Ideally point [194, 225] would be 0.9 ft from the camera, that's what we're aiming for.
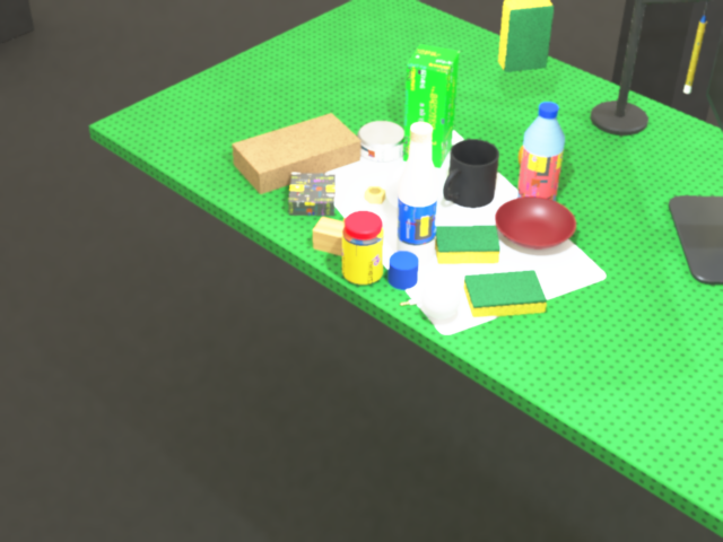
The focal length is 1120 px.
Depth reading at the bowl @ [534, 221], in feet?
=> 5.9 ft
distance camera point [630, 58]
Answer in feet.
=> 6.4 ft
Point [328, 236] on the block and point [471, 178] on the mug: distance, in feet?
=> 0.8 ft
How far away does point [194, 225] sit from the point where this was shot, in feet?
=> 10.2 ft
